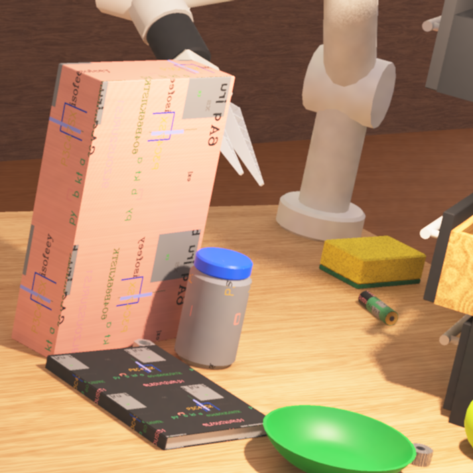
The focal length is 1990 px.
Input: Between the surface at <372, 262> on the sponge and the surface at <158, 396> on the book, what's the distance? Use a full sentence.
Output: Between the surface at <372, 262> on the sponge and the surface at <158, 396> on the book, the distance is 0.56 meters.
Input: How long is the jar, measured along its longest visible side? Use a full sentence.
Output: The span of the jar along its longest direction is 0.12 meters.
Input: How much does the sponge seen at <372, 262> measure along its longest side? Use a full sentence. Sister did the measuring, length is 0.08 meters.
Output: Along its longest axis, the sponge seen at <372, 262> measures 0.08 meters.
